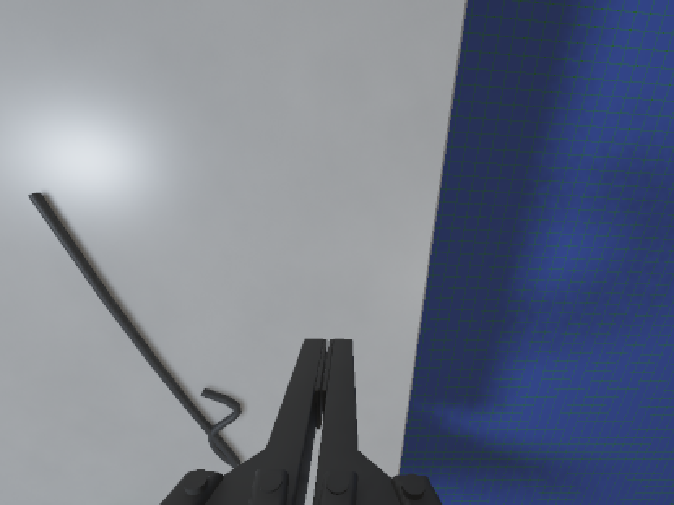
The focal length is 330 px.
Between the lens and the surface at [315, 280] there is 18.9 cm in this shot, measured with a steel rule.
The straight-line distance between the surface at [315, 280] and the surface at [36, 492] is 24.9 cm.
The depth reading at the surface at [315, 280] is 18.9 cm.
